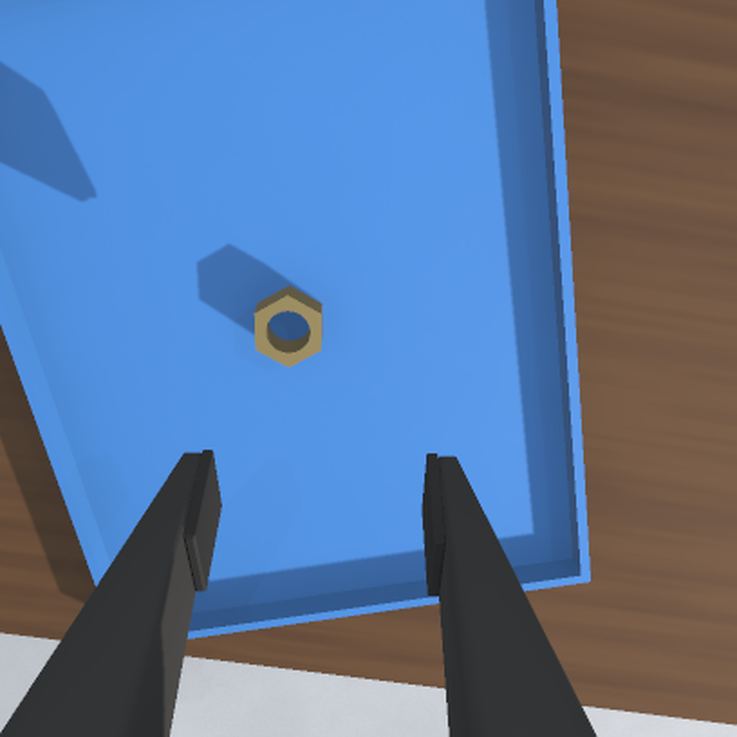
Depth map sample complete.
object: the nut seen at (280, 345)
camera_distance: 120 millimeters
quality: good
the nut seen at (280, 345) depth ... 120 millimeters
